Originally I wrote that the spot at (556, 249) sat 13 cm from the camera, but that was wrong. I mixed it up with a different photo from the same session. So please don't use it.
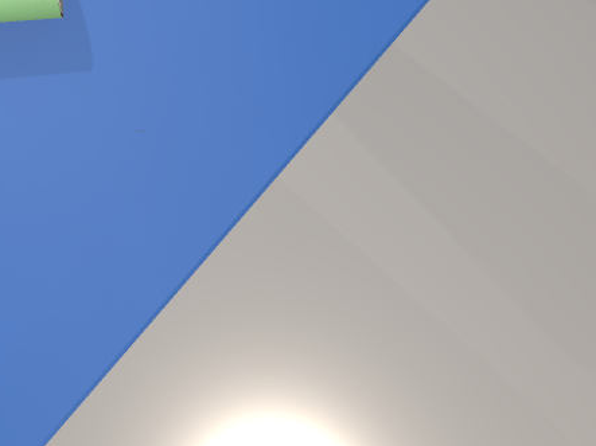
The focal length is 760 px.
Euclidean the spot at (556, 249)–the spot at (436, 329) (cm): 22
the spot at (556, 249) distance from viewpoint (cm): 113
